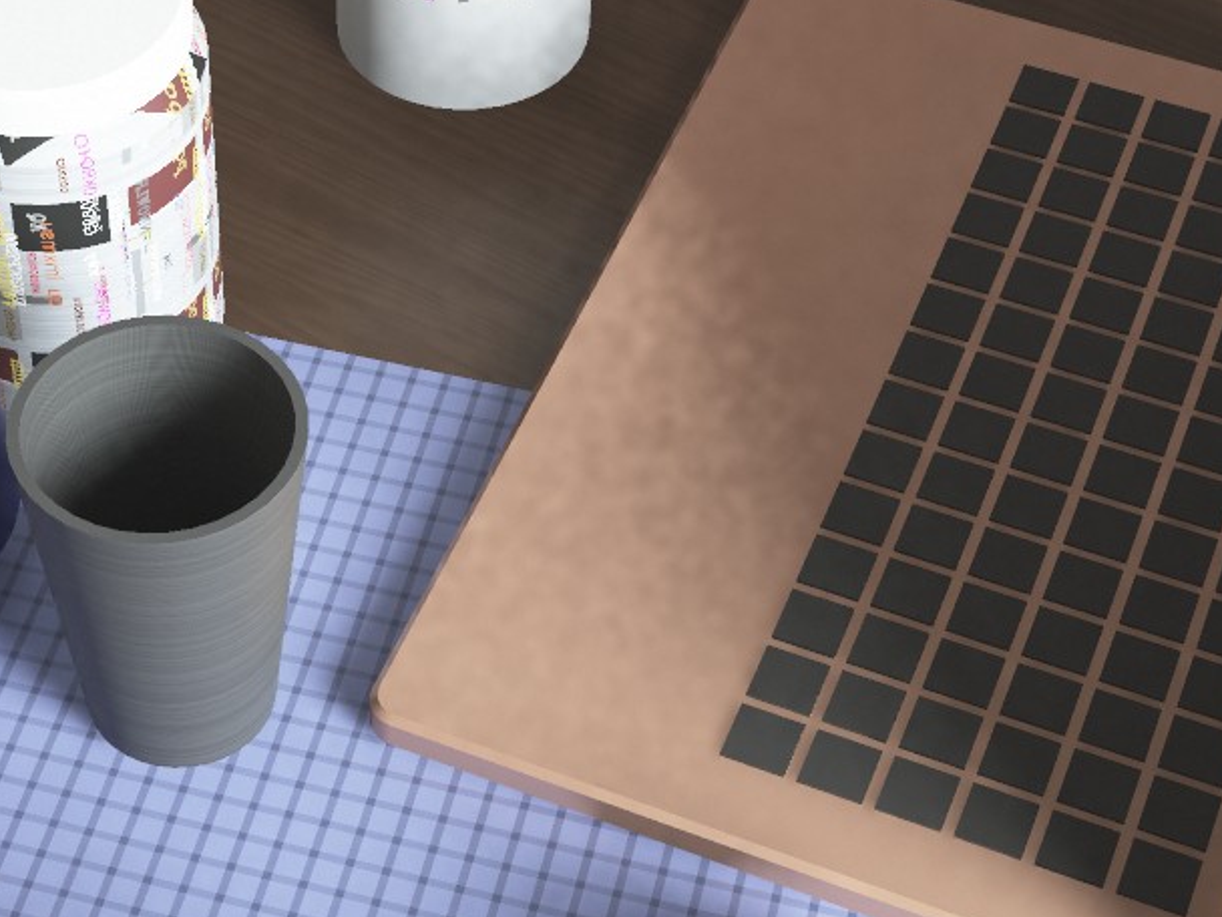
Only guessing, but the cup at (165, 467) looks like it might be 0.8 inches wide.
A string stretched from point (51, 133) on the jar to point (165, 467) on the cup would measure 3.3 inches.
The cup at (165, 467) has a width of 2.4 inches.
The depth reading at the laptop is 29.3 inches.
